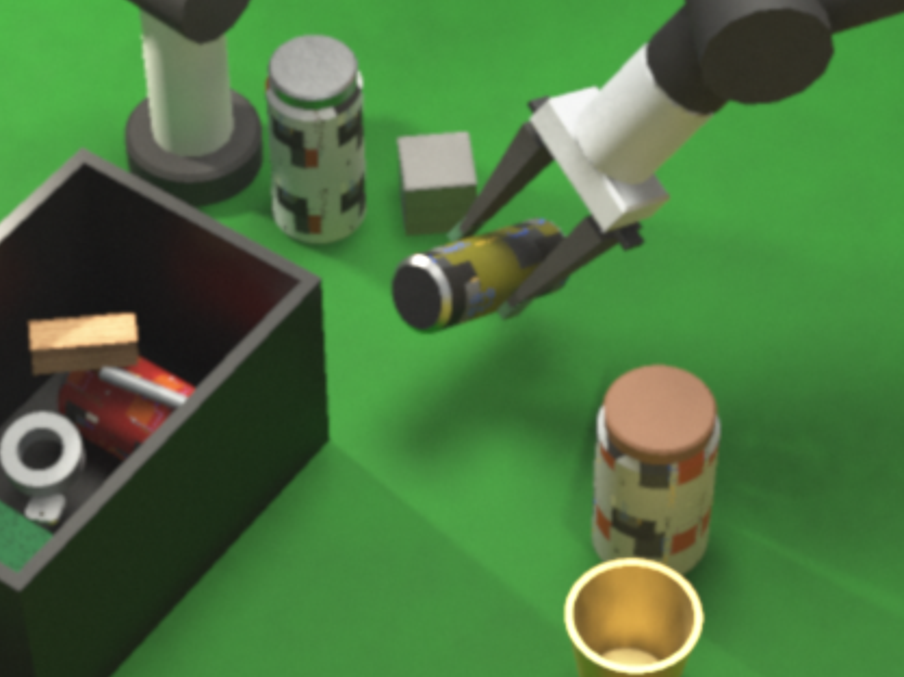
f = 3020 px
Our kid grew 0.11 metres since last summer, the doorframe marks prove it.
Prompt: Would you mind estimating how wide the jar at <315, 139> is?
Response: 0.07 metres

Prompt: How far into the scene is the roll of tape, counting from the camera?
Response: 2 metres

